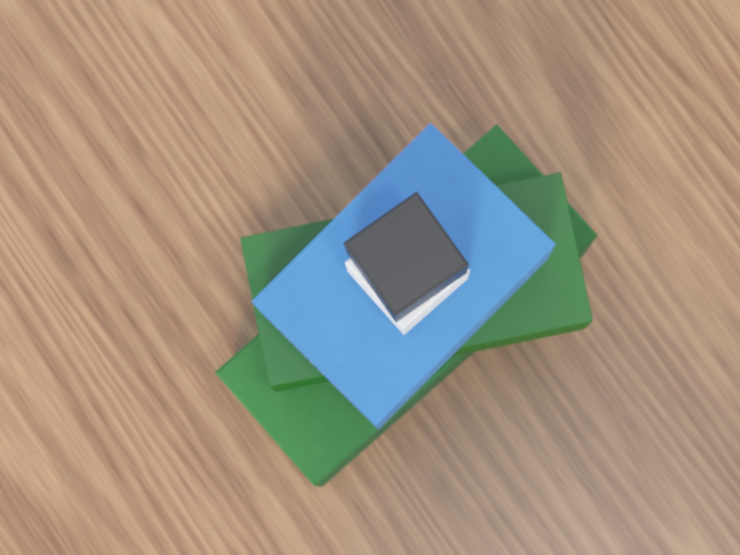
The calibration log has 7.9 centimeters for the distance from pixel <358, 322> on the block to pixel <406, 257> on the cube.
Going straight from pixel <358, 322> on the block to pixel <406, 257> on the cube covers 7.9 centimeters.
